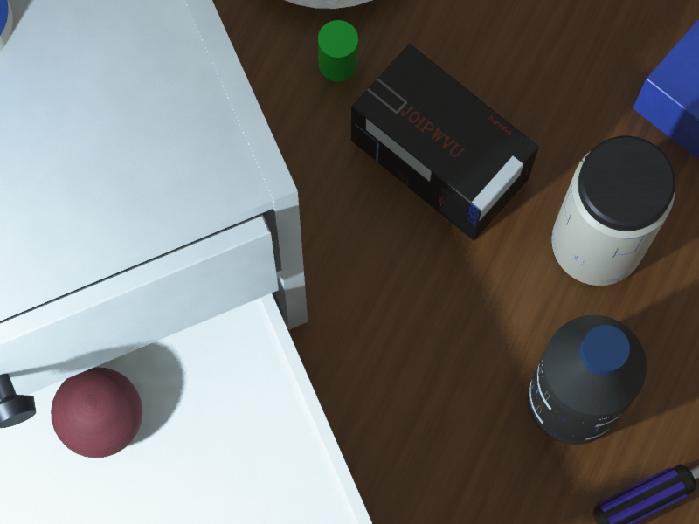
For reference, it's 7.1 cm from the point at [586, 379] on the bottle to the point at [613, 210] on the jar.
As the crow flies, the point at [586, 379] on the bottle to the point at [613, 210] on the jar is 7.1 cm.
